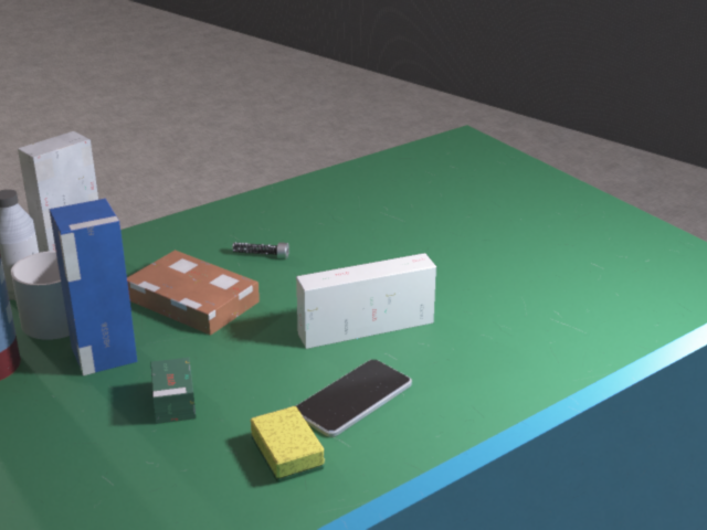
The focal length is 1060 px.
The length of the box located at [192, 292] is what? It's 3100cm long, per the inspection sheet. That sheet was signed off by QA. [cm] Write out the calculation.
3100cm can't be right, so I'll go by the picture.
Distance ≈ 148.3 cm
Edge pixels: (138, 271), (243, 312)
Size in the image = √((243 - 138)² + (312 - 271)²) = 113 px
Physical size = distance · size in the image / focal length = 148.3 · 113 / 1060 = 15.8 cm
